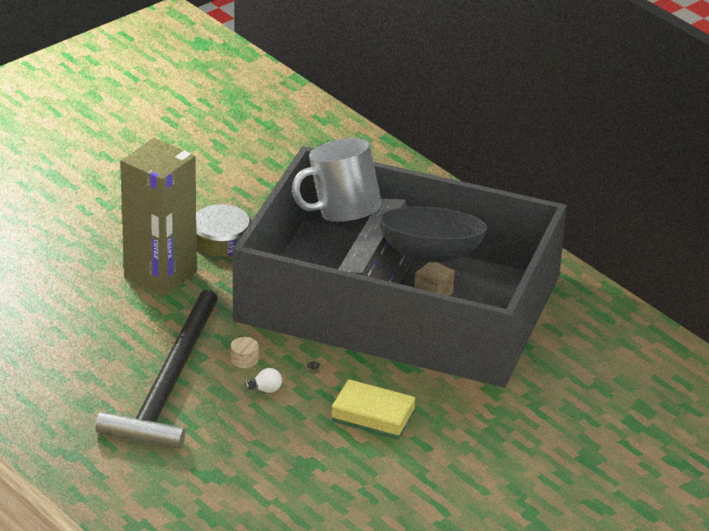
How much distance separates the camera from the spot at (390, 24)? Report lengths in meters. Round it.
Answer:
3.9 m.
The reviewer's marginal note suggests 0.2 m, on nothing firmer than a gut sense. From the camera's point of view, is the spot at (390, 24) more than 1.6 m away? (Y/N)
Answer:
Y
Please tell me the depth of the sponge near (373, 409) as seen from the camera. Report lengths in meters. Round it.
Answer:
Close to 3.2 m.
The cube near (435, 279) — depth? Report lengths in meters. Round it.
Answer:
Roughly 3.4 m from the viewpoint.
